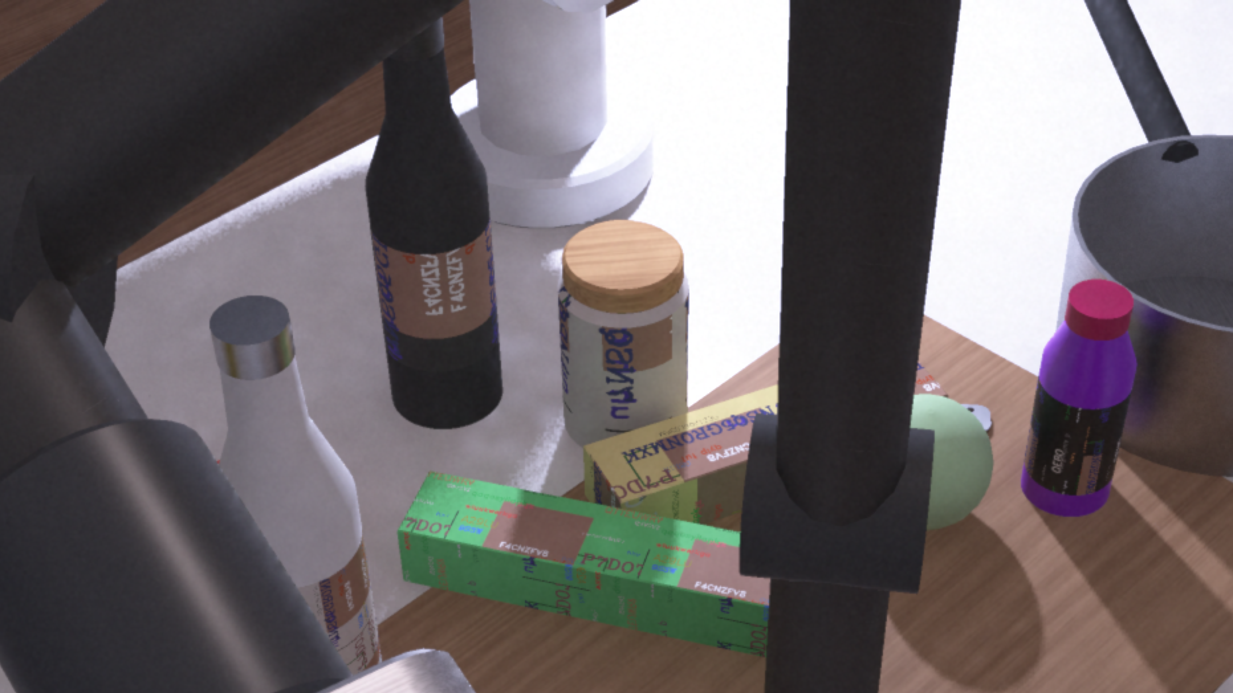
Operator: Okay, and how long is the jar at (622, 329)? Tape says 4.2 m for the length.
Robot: That 4.2 m doesn't fit this picture. I'd estimate 4.2 in.
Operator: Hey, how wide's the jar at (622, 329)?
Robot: approximately 2.5 in
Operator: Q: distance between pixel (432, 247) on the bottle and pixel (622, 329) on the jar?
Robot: approximately 4 in
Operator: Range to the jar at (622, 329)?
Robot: approximately 38 in
